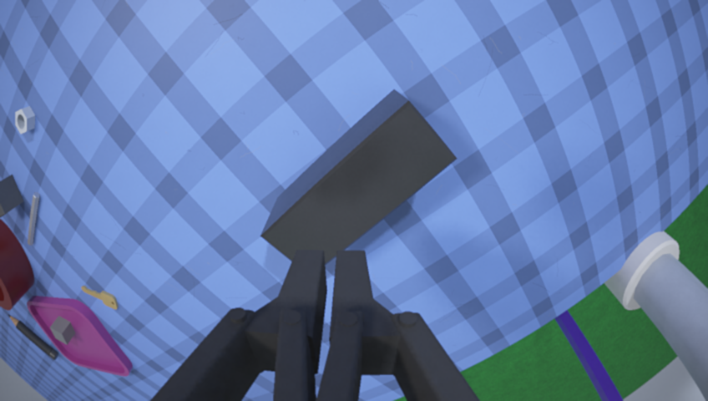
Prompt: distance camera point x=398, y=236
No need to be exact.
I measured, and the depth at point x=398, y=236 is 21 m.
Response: That 21 m doesn't fit this picture. I'd estimate 21 cm.

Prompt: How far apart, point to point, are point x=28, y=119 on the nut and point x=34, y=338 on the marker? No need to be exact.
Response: 39 cm

